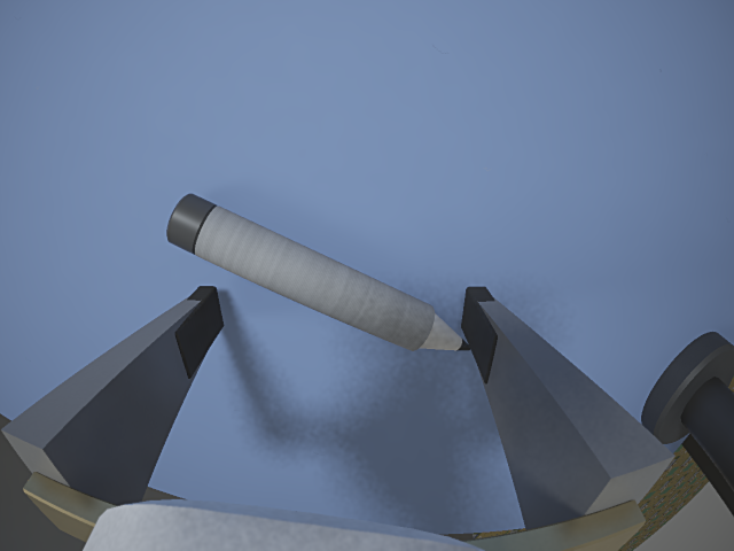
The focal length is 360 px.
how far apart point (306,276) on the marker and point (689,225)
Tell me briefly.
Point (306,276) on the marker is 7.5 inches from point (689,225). 7.5 inches
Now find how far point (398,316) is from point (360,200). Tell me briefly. I get 1.7 inches.
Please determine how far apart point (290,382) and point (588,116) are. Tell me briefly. 6.7 inches
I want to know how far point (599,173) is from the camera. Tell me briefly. It's 4.7 inches away.
